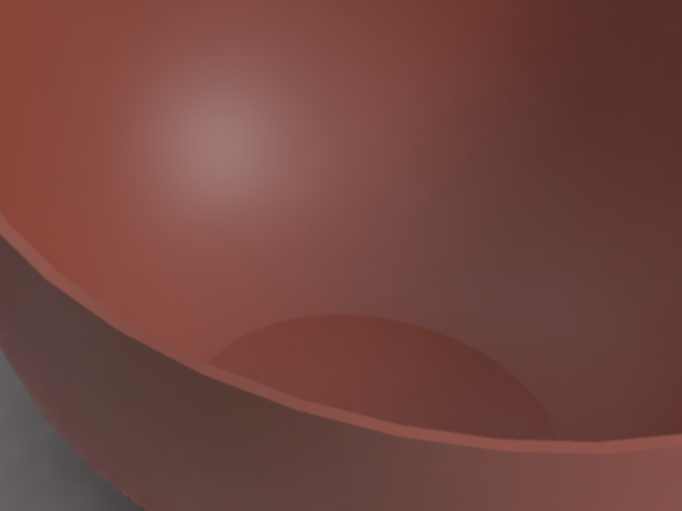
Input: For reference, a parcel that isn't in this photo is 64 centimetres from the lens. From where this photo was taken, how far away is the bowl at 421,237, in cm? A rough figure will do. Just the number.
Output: 58
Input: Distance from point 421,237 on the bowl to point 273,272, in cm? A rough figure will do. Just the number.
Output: 4
